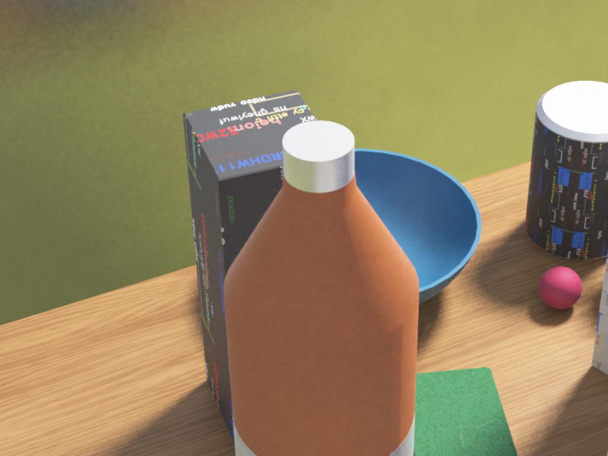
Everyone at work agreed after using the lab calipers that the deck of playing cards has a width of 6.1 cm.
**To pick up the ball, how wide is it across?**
2.8 cm

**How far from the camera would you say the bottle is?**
59.7 cm

